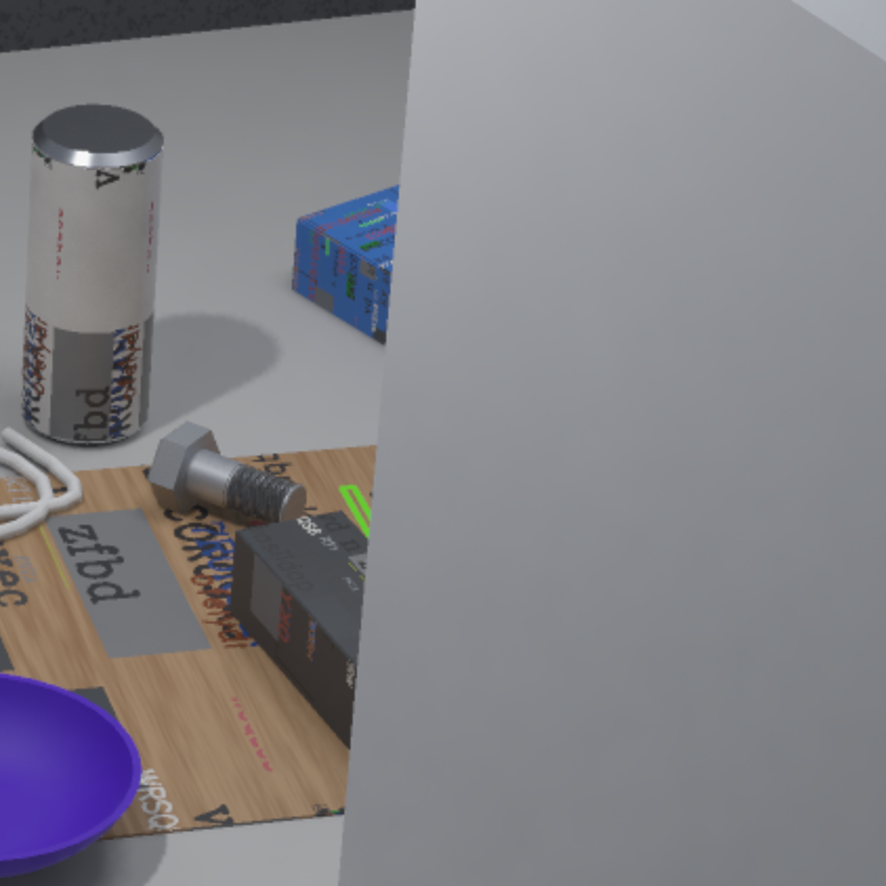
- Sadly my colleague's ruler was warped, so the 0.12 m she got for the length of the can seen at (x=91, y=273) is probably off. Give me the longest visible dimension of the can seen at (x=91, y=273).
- 0.14 m.
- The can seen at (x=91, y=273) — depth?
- 1.9 m.
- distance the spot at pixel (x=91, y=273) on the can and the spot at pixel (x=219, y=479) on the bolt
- 0.1 m.
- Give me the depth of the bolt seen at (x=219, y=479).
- 1.89 m.
